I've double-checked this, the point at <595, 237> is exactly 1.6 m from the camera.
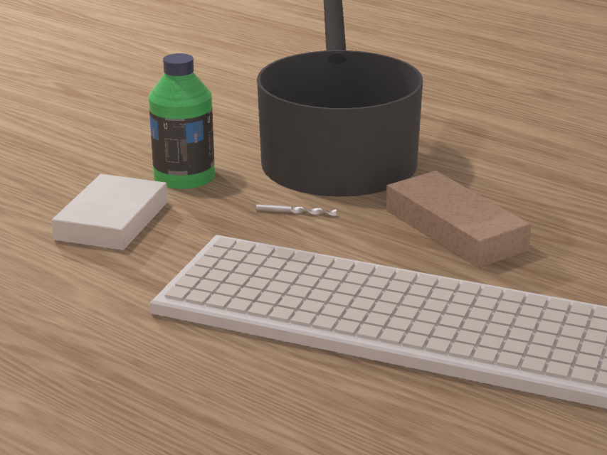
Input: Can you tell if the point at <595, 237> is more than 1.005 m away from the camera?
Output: yep
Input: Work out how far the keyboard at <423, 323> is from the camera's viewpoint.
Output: The keyboard at <423, 323> is at a depth of 1.378 m.
